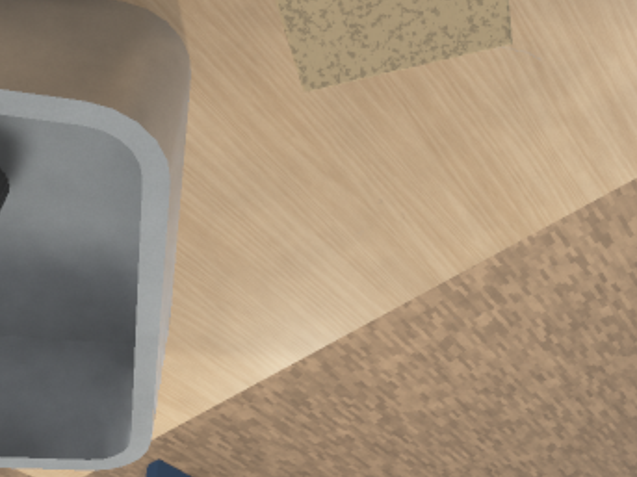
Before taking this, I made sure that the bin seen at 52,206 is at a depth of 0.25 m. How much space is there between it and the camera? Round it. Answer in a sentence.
The bin seen at 52,206 sits 0.25 m from the camera.
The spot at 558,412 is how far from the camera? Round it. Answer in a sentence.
The camera sees the spot at 558,412 at a depth of 1.72 m.
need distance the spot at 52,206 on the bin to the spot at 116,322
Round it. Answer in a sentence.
The direct distance between the spot at 52,206 on the bin and the spot at 116,322 works out to 0.06 m.
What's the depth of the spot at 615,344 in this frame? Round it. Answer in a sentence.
Along the camera's viewing axis, the spot at 615,344 is 1.55 m out.
